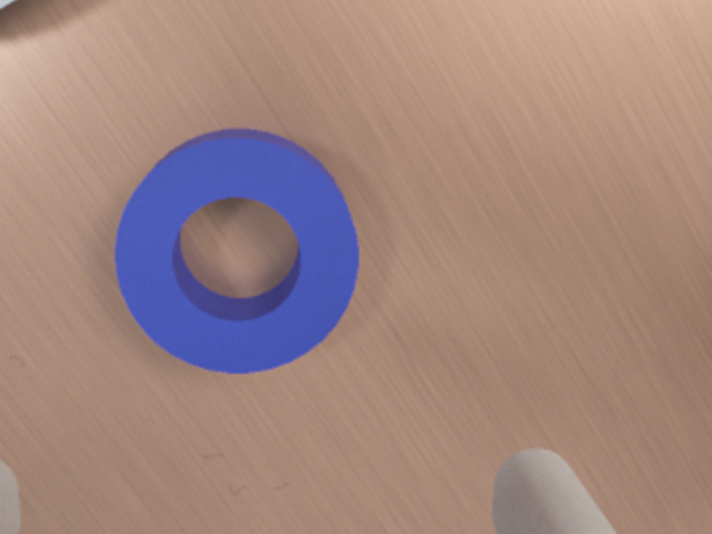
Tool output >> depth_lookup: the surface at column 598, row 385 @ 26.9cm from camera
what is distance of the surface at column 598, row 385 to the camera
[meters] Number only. 0.269
